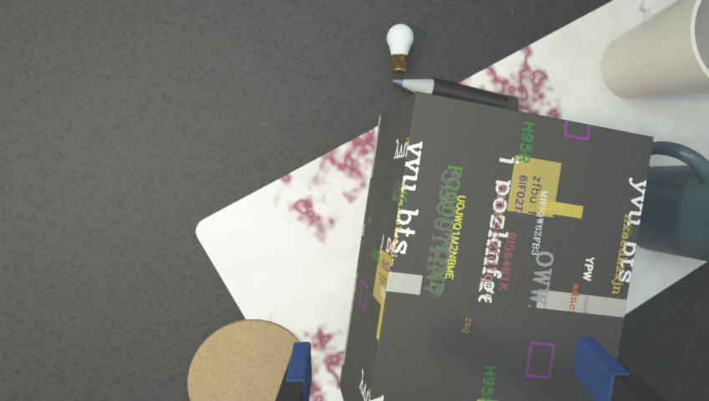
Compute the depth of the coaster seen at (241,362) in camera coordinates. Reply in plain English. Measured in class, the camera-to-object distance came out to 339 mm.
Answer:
Depth: 339 mm.
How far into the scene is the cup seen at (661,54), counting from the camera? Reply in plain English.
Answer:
That's 312 mm.
